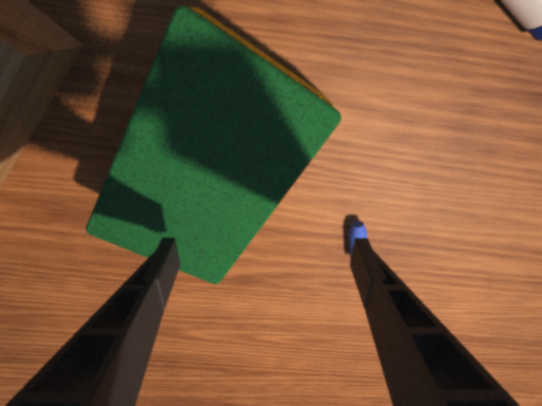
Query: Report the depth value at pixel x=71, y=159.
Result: 15.5 cm
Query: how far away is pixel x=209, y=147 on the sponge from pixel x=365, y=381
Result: 25.8 cm
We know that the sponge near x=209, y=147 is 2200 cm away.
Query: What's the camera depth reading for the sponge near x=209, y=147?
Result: Roughly 12.2 cm. The 2200 cm figure must have the wrong number or unit.
